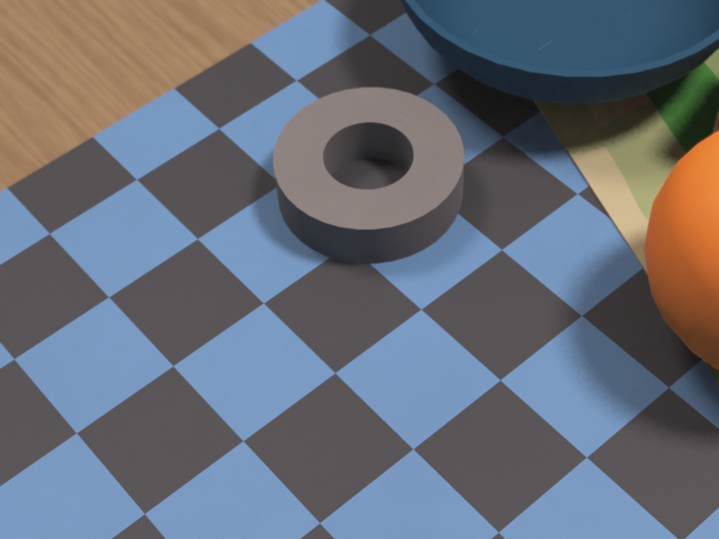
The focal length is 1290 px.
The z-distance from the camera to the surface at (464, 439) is 40.6 centimeters.
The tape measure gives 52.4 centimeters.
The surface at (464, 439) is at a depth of 52.4 centimeters.
